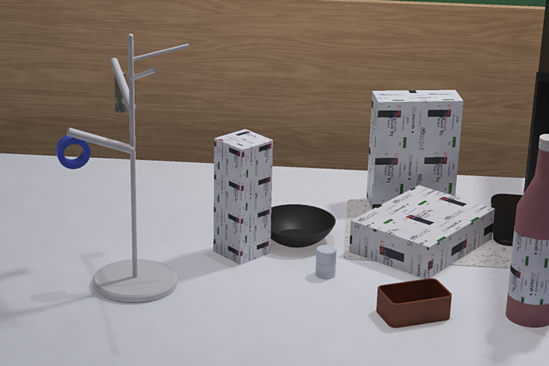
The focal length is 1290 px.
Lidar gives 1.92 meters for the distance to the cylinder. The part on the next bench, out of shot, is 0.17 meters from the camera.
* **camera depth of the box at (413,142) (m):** 2.13
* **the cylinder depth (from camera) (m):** 1.92
